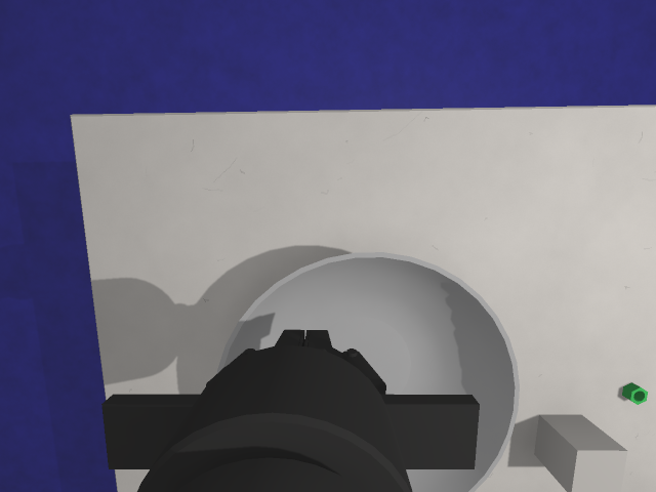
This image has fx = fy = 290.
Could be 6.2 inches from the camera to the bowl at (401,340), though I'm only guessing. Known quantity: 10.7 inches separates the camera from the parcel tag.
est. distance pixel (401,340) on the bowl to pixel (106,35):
40.6 inches
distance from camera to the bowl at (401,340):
8.6 inches
